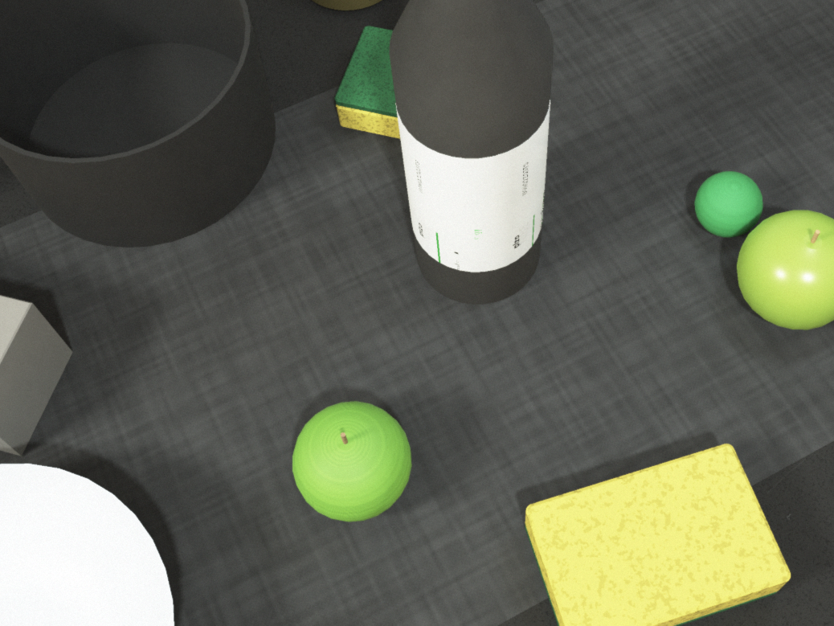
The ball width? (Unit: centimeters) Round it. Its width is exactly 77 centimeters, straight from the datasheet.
That 77 centimeters doesn't fit this picture. I'd estimate 4 centimeters.

